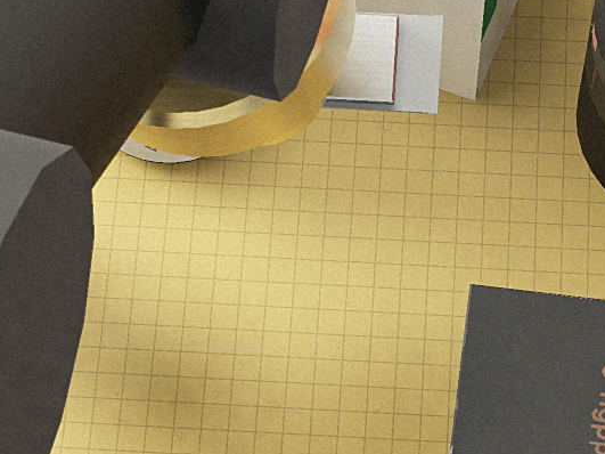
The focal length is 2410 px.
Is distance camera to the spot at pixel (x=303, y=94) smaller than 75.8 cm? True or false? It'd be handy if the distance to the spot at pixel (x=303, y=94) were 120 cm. true
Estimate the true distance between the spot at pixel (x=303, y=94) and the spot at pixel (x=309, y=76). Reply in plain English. ~1 cm
